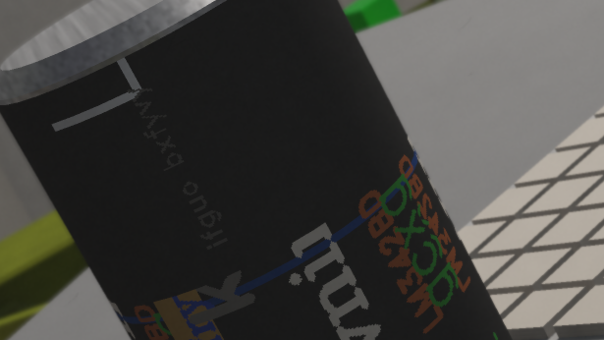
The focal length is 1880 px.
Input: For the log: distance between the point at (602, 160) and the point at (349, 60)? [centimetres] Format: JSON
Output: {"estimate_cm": 15.3}
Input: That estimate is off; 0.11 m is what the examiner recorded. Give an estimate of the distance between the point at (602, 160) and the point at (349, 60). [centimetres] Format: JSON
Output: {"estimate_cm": 11}
